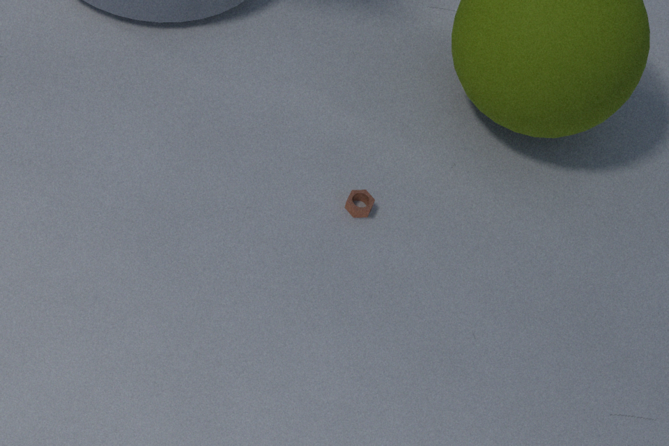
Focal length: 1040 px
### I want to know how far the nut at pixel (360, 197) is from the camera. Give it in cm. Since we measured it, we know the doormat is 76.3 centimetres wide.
around 40.1 centimetres

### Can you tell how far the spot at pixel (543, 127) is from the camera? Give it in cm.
around 40.4 centimetres

